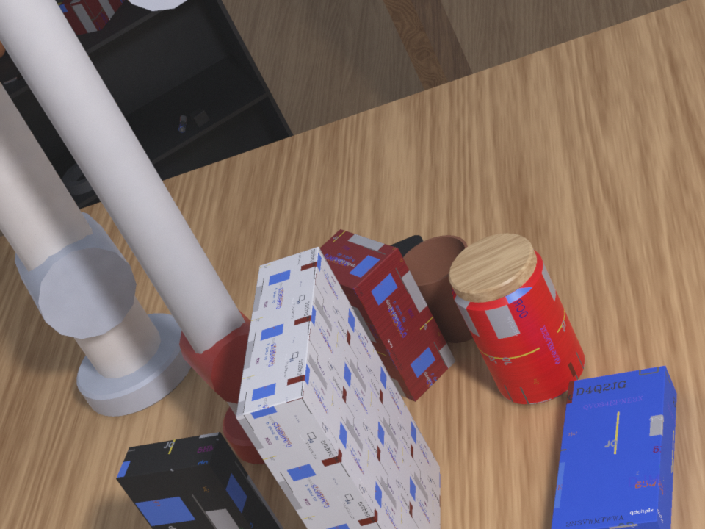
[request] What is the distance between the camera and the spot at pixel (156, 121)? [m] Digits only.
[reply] 3.26
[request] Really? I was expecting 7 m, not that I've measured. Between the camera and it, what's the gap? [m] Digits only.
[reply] 3.26
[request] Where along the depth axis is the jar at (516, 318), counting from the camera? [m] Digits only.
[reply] 1.35
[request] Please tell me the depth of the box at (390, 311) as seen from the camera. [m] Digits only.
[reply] 1.44
